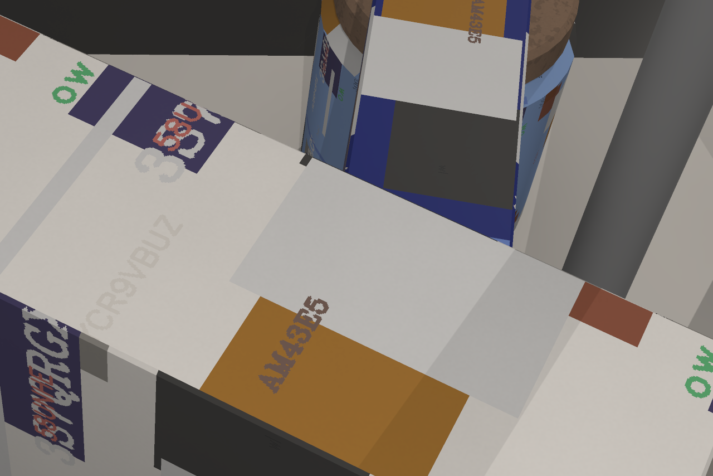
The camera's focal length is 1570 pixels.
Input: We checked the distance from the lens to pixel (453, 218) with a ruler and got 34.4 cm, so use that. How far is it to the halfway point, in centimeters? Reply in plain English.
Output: Going by the figure you gave, it's 17.2 cm.
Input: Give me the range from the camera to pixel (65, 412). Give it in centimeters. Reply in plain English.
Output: The depth of pixel (65, 412) is 31.2 cm.
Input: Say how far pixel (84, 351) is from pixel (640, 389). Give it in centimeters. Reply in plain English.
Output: A straight line from pixel (84, 351) to pixel (640, 389) would be 10.4 cm long.
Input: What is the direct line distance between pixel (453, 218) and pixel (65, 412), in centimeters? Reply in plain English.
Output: The vector from pixel (453, 218) to pixel (65, 412) has a length of 9.4 cm.
